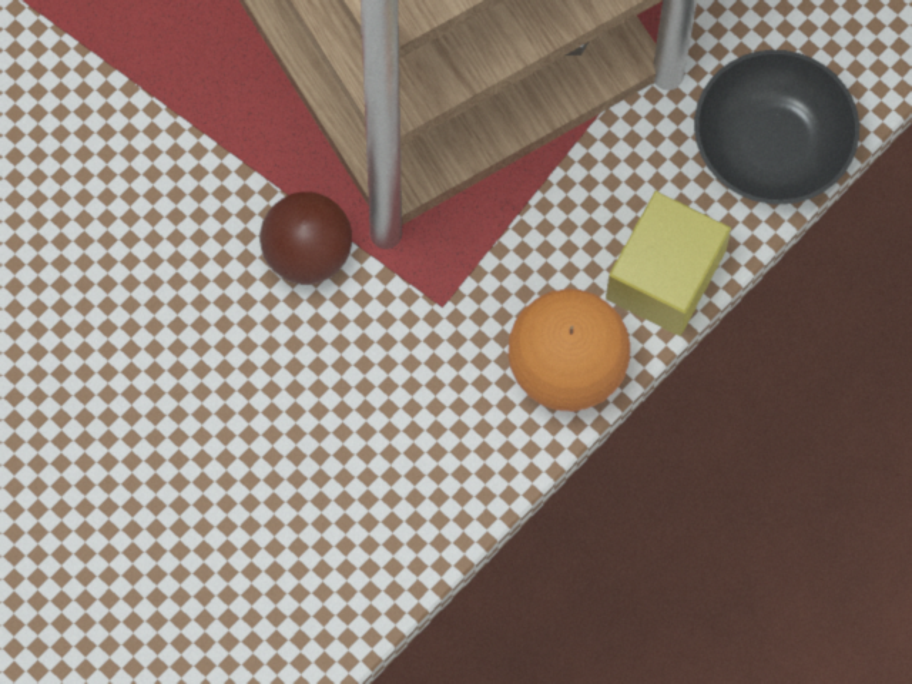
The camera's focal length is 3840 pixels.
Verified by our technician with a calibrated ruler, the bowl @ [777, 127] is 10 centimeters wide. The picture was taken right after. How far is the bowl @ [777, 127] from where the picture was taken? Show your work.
Actual size = 10.0 cm (your figure)
Opposite edges: (694, 127), (858, 127)
Apparent size = 858 − 694 = 164 px
Distance = focal length × actual size / apparent size = 3840 × 10.0 / 164 = 234.1 cm
